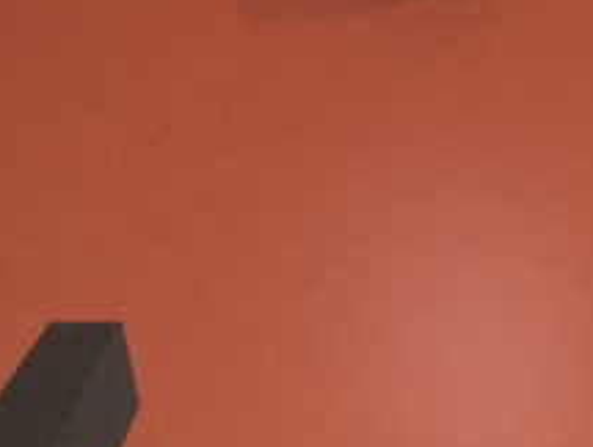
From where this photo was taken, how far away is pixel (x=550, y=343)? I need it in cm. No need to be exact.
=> 28 cm
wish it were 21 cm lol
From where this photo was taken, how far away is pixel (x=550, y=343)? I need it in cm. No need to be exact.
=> 28 cm
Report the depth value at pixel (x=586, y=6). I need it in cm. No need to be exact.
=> 22 cm
